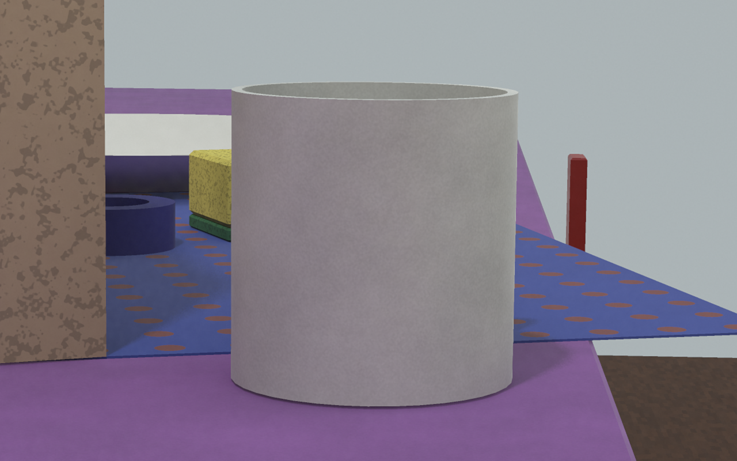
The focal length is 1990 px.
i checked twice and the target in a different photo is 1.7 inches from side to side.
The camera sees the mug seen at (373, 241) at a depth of 21.1 inches.
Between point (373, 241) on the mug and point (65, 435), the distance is 3.8 inches.
